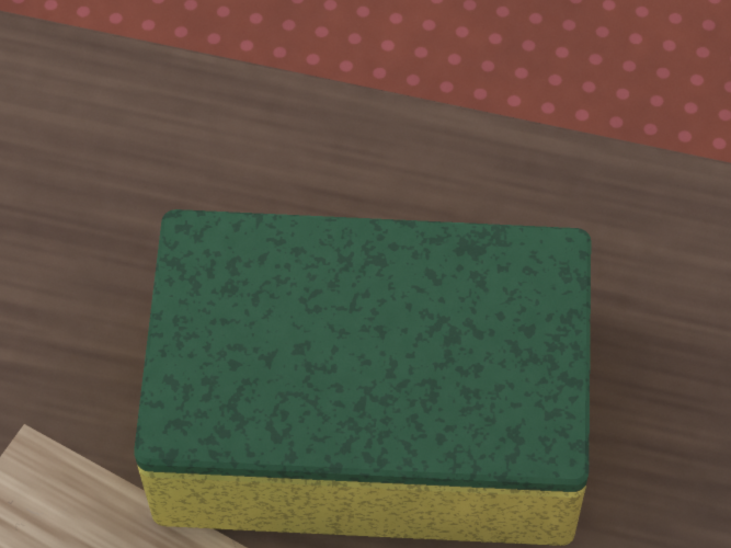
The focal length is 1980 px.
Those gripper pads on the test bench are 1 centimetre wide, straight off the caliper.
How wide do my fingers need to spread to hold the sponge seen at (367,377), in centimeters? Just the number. 9.9
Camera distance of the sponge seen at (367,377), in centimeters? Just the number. 43.9
